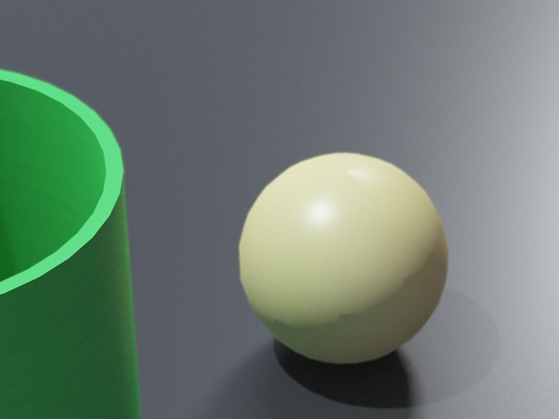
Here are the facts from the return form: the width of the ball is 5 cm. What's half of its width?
Going by the figure you gave, it's 2.5 cm.

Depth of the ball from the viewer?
54.8 cm.

